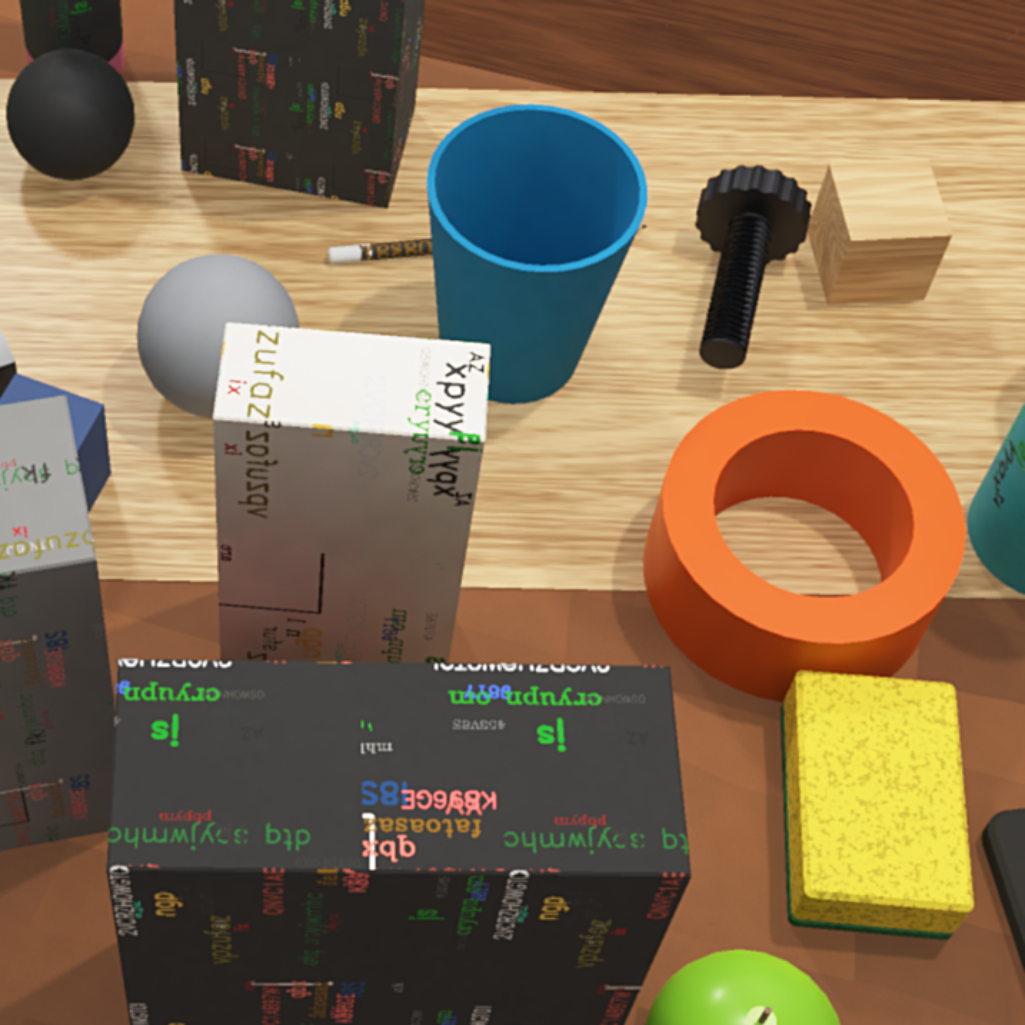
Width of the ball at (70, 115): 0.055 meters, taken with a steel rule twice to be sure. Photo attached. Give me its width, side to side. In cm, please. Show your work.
Real size = 5.5 cm (given)
There's nothing to calculate: the width is 5.5 cm.
